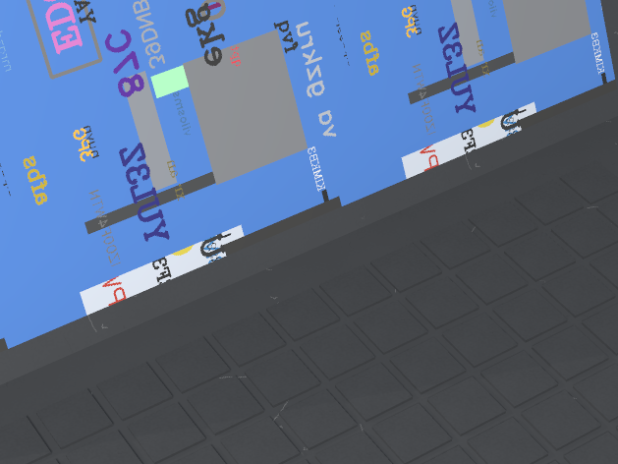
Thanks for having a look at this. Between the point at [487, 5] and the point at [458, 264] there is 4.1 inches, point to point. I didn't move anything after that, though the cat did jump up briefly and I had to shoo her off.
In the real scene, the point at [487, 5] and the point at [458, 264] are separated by 4.1 inches, point to point.
